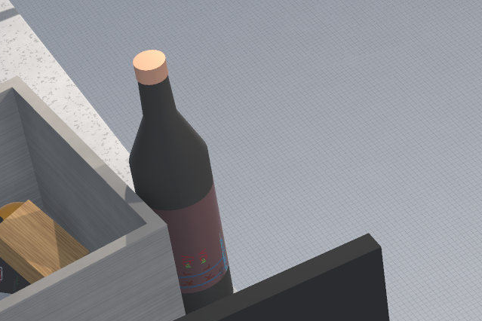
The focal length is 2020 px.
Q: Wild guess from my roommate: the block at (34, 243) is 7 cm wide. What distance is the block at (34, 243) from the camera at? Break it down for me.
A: True size ≈ 7.3 cm
Endpoints: (4, 219), (60, 268)
Size in pixels = √((60 - 4)² + (268 - 219)²) = 74 px
Distance from the camera = focal length · true size / size in pixels = 2020 · 7.3 / 74 = 199.3 cm
